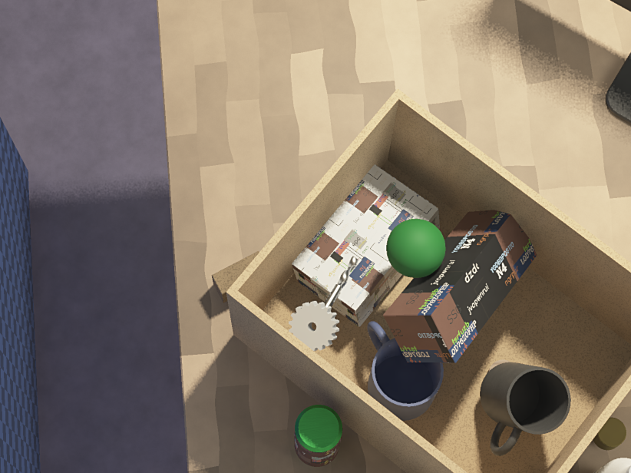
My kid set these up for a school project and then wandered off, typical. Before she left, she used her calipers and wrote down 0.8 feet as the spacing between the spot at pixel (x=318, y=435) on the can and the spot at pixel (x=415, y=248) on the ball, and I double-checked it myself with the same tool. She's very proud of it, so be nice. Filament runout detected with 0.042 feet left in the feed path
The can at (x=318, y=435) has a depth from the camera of 6 feet.
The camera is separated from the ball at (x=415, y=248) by 6 feet.
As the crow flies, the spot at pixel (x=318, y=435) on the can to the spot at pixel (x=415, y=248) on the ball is 0.8 feet.
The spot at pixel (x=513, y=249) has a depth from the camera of 6.3 feet.
